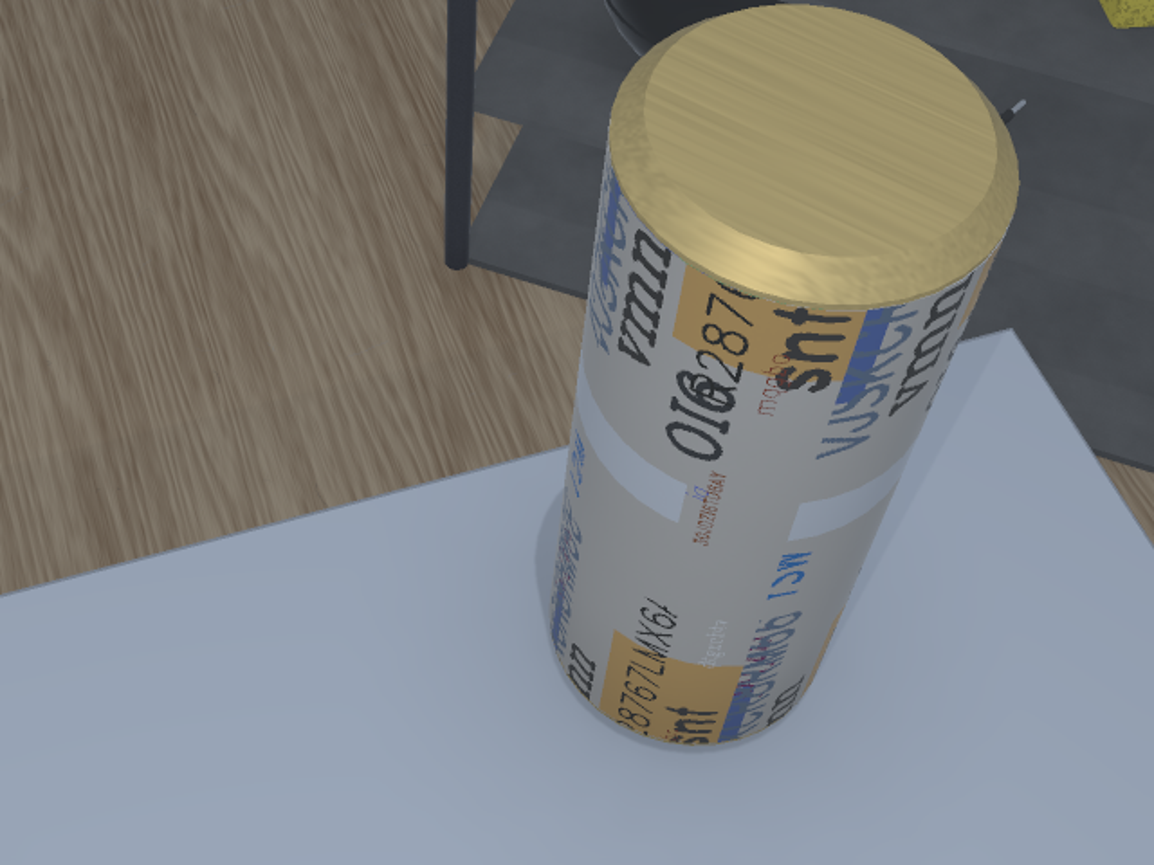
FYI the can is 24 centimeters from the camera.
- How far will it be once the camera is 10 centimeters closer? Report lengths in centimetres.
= 14
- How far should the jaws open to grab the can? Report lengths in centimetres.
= 6
